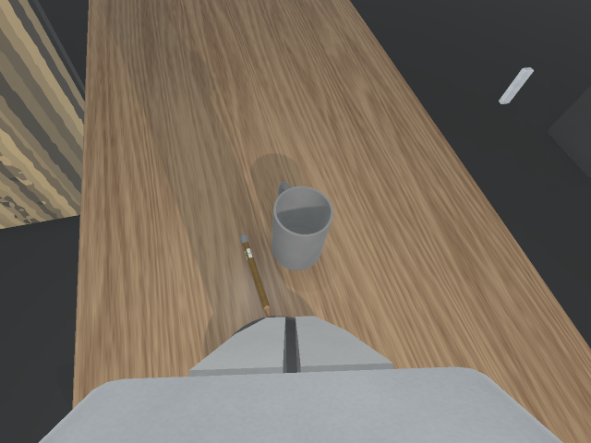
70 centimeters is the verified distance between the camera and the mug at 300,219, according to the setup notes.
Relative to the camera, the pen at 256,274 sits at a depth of 65.3 centimeters.
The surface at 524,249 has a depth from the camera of 203.2 centimeters.
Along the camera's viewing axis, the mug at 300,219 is 70 centimeters out.
